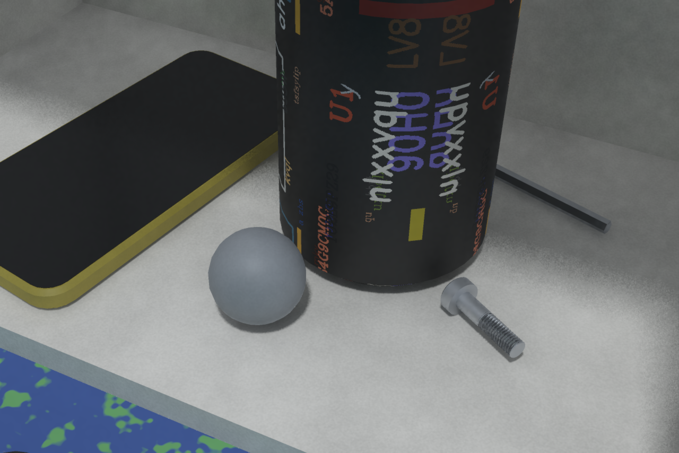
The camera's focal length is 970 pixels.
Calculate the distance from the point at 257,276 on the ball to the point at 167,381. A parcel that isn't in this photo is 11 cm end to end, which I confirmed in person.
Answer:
Looks like 3.9 cm.
